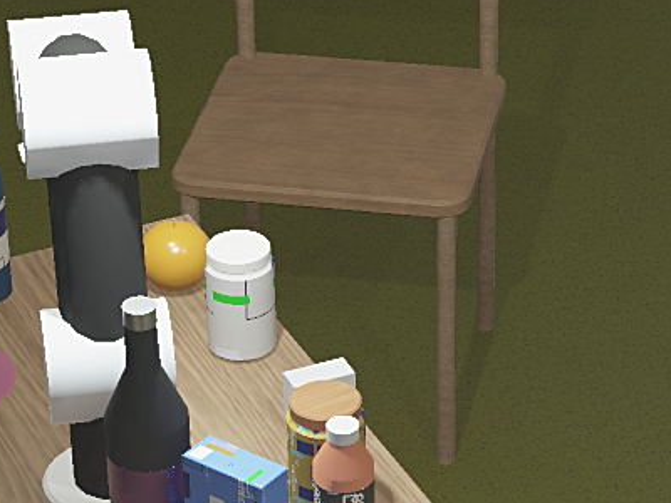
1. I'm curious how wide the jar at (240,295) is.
0.07m
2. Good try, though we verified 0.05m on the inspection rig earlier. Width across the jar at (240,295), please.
0.05m
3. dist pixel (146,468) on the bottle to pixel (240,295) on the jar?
0.3m
